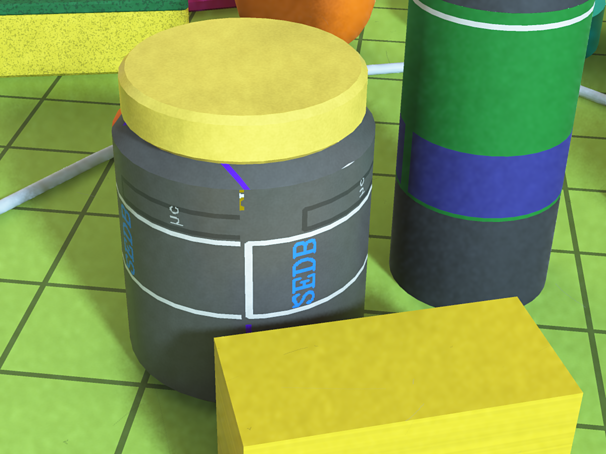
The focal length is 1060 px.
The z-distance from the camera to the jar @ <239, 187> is 29.1 cm.
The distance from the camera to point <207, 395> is 33.4 cm.
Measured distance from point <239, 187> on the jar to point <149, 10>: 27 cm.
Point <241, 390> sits 28.1 cm from the camera.
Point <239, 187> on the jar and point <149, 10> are 27 cm apart.
